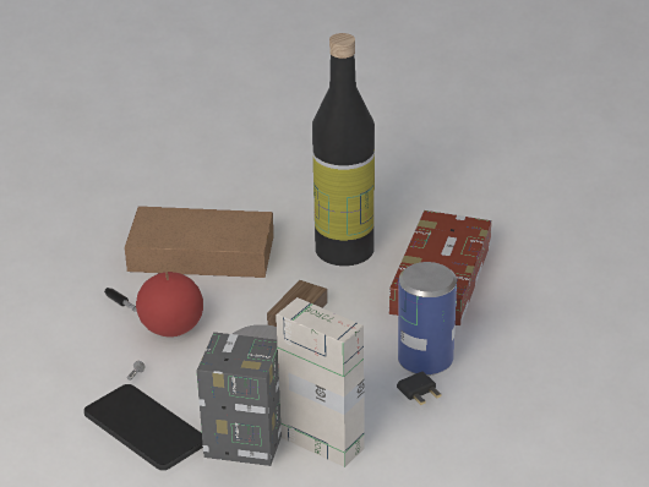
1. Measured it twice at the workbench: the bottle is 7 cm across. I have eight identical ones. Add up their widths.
56 cm
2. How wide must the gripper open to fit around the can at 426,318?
6 cm
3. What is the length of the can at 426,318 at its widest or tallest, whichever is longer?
12 cm
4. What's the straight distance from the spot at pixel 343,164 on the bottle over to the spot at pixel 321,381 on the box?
34 cm
